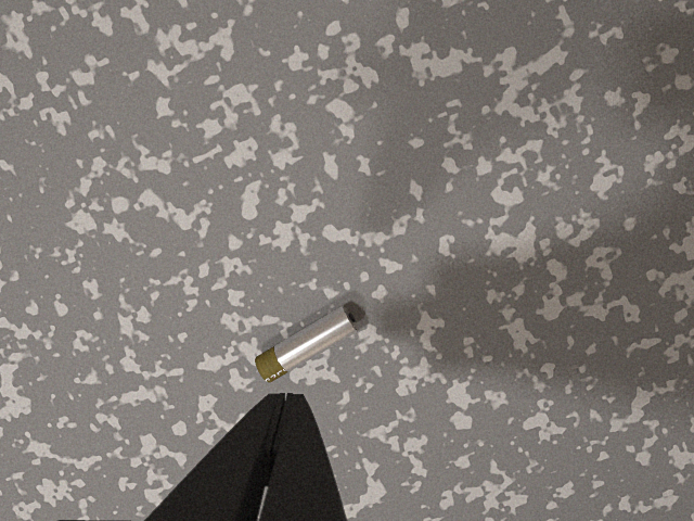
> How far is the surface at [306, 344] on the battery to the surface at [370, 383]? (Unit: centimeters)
4.2 cm
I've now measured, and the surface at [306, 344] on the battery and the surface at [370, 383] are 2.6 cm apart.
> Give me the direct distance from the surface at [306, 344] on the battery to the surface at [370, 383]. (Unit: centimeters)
2.6 cm
